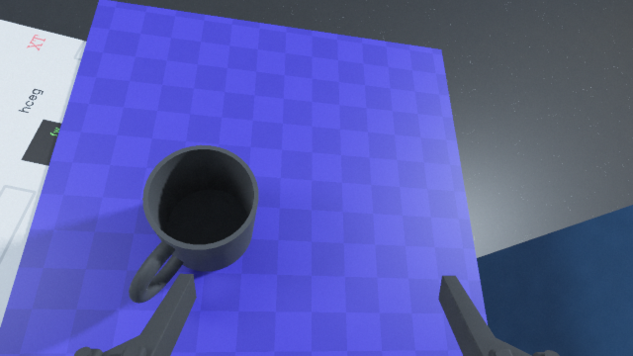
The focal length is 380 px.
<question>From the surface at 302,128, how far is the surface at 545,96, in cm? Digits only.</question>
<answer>146.2</answer>
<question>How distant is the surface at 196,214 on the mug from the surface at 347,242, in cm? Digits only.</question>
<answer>12.6</answer>
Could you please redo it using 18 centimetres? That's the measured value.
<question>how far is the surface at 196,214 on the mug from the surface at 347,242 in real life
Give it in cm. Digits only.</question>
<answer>18</answer>
